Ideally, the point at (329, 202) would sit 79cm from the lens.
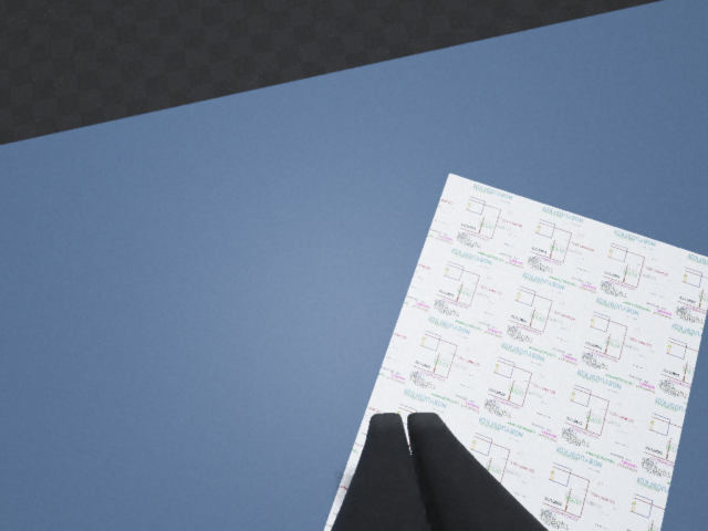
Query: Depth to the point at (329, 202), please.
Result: 38.9cm.
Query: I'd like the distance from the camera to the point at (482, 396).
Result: 35.1cm.
